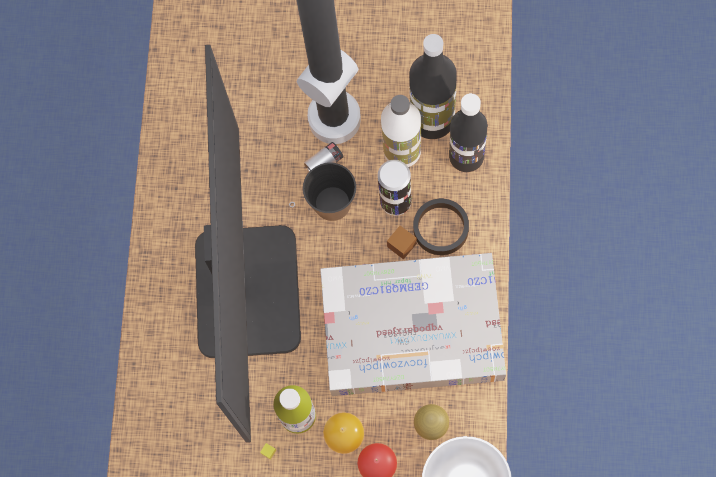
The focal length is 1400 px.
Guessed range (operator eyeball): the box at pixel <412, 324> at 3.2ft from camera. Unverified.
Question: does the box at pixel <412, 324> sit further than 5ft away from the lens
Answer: yes

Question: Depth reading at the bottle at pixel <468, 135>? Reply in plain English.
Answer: 7.3ft, roughly.

